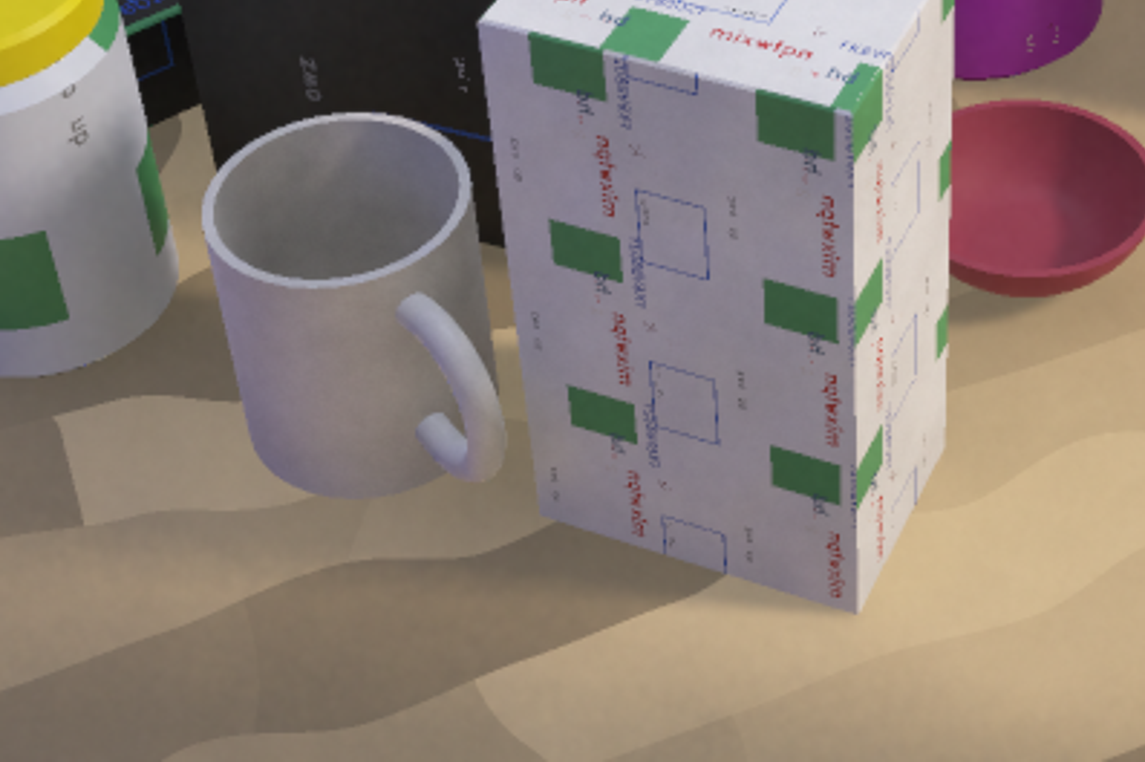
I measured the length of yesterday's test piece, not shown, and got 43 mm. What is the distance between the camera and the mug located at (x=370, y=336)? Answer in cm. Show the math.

True span ≈ 6.7 cm
Edge pixels: (226, 325), (483, 286)
Span in pixels = √((483 − 226)² + (325 − 286)²) = 260 px
Focal length ≈ 2510 px
Depth = focal length × true span ÷ span in pixels = 2510 × 6.7 ÷ 260 = 64.7 cm
